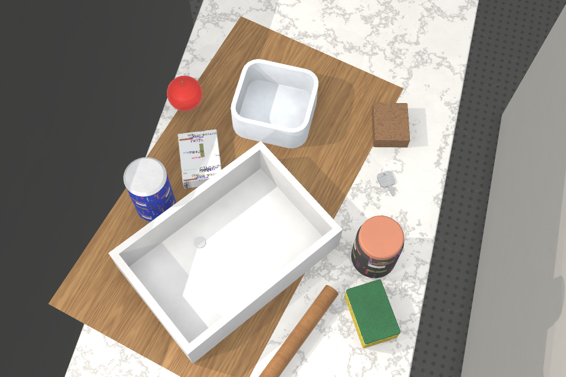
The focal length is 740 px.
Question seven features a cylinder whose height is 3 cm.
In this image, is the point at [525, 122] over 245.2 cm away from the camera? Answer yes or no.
no
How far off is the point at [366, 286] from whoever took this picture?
I'd say 114.7 cm.
